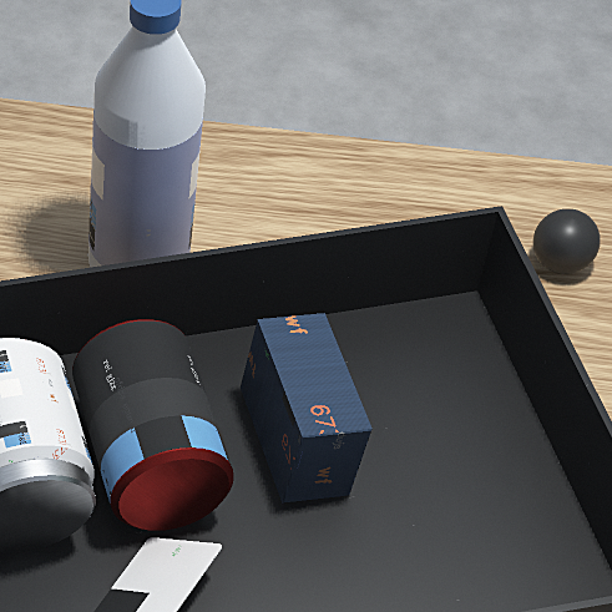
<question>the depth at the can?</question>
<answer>45.5 inches</answer>
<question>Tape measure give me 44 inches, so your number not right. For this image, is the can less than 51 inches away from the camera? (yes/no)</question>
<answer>yes</answer>
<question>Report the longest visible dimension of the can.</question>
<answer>4.8 inches</answer>
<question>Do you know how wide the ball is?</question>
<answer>1.6 inches</answer>
